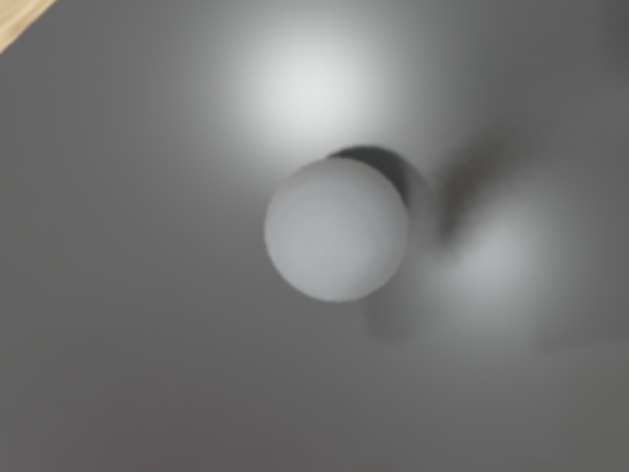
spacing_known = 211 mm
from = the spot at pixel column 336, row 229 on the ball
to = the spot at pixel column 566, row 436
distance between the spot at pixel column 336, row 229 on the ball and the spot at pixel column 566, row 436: 211 mm
